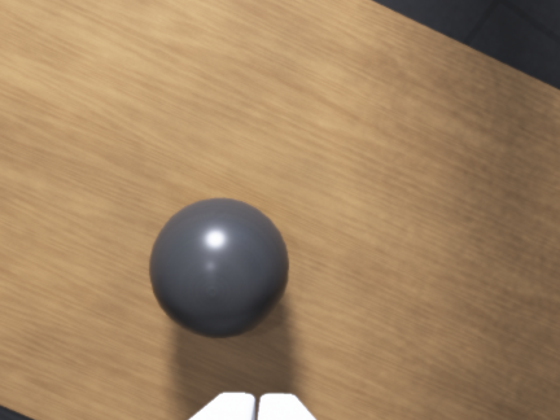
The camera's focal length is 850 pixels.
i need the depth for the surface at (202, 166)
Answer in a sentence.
Along the camera's viewing axis, the surface at (202, 166) is 42.9 cm out.
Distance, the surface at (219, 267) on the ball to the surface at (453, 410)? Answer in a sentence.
Going straight from the surface at (219, 267) on the ball to the surface at (453, 410) covers 16.9 cm.
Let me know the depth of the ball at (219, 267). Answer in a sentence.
The z-distance from the camera to the ball at (219, 267) is 37.4 cm.
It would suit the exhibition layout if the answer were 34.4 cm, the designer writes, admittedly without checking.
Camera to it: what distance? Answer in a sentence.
Seen from the camera, the ball at (219, 267) lies at a depth of 37.4 cm.
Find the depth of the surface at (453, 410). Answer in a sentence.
The camera is separated from the surface at (453, 410) by 46.2 cm.
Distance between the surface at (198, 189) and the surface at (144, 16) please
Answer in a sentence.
From the surface at (198, 189) to the surface at (144, 16) it is 9.1 cm.
